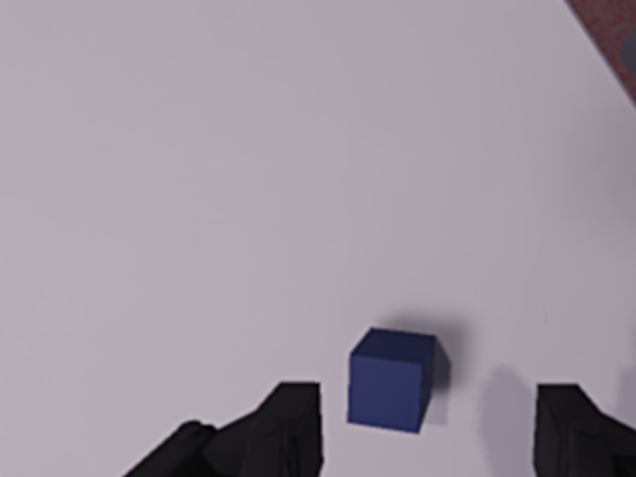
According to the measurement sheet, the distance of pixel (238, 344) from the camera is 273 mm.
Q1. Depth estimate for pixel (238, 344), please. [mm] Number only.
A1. 273

